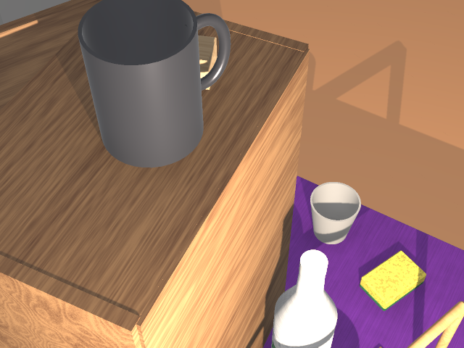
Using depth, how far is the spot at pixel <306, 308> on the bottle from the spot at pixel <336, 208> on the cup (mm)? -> roughly 370 millimetres
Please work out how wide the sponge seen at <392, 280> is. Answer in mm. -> roughly 59 millimetres
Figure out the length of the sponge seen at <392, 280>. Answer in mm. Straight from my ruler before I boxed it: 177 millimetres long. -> 177 millimetres
